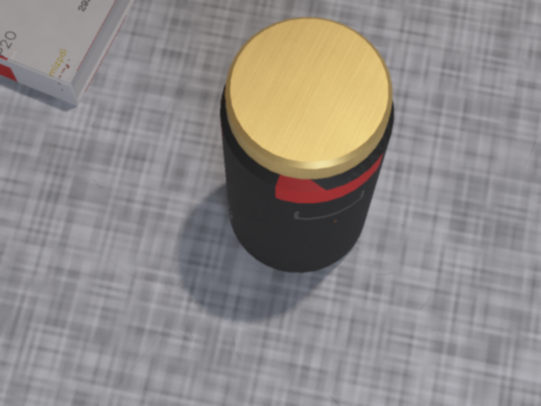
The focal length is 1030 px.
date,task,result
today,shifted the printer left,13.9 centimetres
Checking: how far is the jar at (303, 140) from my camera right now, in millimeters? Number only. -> 392
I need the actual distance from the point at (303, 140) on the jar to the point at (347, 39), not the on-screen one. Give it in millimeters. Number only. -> 47
